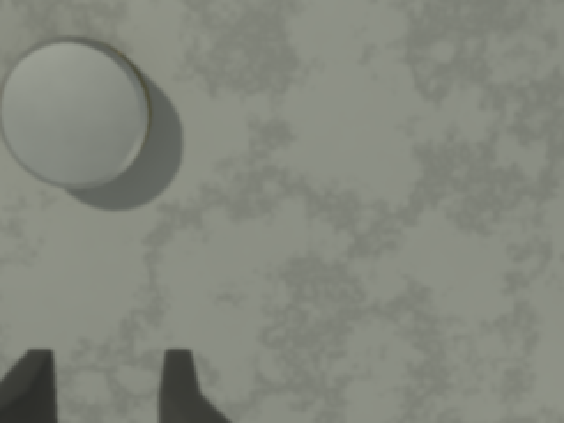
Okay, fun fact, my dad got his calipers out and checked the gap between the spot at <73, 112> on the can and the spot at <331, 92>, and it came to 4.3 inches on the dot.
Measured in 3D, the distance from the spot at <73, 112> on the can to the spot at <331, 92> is 4.3 inches.
